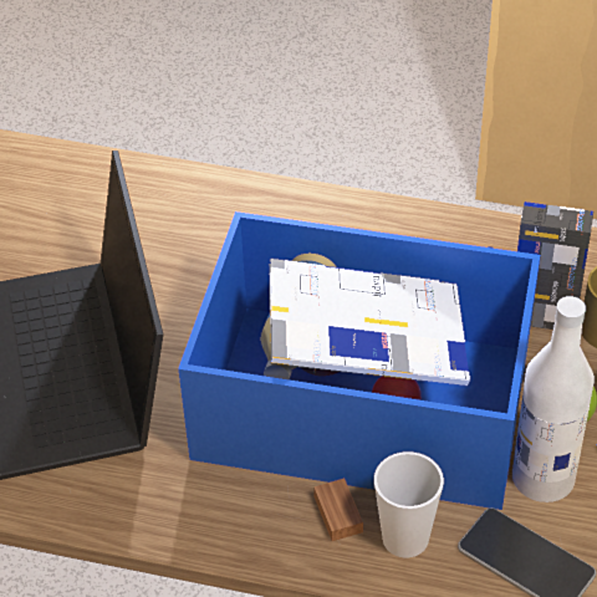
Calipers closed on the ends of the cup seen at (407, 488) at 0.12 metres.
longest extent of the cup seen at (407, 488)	0.12 metres
